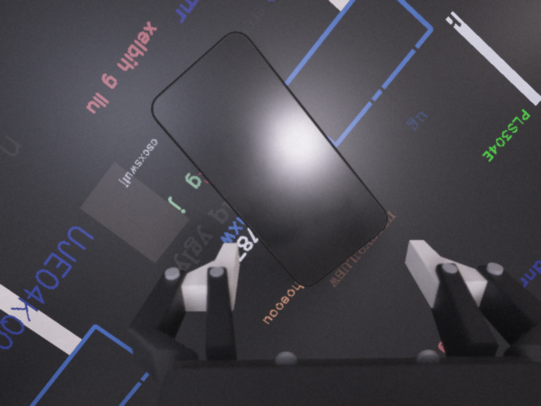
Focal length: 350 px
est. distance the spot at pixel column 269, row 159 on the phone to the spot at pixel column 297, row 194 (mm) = 27
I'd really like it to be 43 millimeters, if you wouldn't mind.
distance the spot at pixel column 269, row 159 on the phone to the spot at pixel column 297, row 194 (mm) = 27
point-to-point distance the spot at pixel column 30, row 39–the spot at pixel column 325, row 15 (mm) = 171
